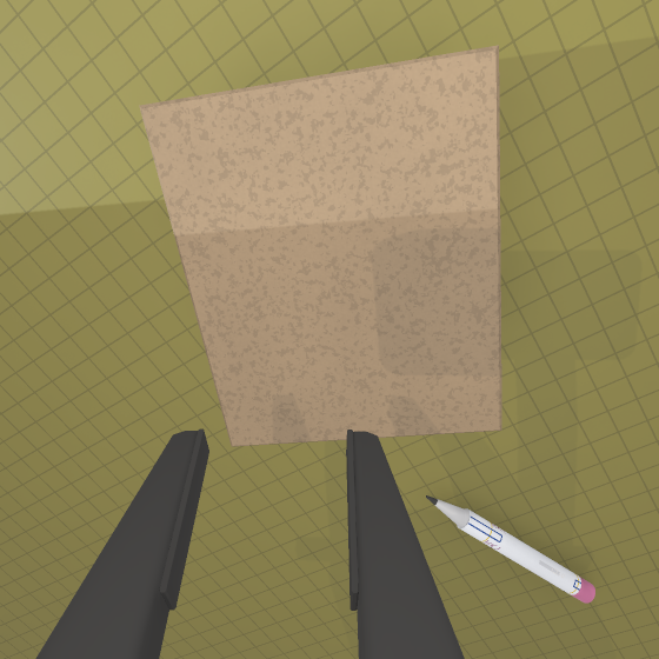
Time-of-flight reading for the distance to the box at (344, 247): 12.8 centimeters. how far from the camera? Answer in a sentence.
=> Relative to the camera, the box at (344, 247) sits at a depth of 12.8 centimeters.
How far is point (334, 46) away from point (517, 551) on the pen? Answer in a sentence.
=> As the crow flies, point (517, 551) on the pen to point (334, 46) is 23.2 centimeters.
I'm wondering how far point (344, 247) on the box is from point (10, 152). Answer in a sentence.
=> The vector from point (344, 247) on the box to point (10, 152) has a length of 15.2 centimeters.
